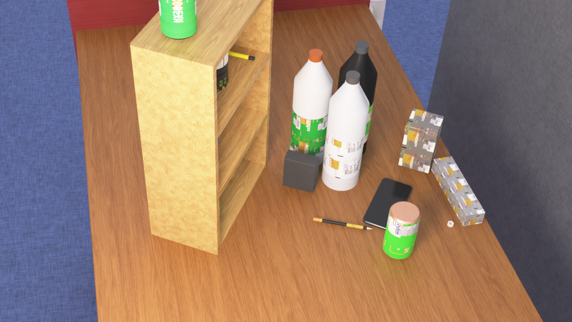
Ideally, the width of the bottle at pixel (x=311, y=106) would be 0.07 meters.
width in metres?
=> 0.08
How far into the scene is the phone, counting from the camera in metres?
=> 1.83
